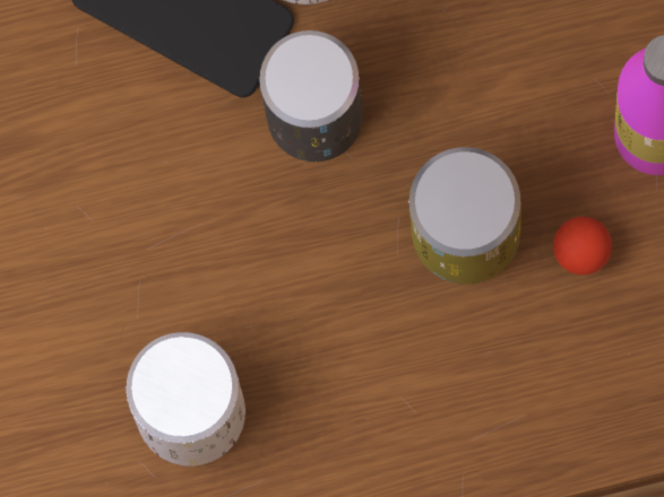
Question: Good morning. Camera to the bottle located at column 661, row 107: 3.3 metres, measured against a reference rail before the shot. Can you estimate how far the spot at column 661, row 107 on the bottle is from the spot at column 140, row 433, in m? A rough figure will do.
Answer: approximately 0.4 metres

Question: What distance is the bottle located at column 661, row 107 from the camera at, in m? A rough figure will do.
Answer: 3.3 metres

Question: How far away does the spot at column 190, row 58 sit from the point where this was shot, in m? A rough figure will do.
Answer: approximately 3.5 metres

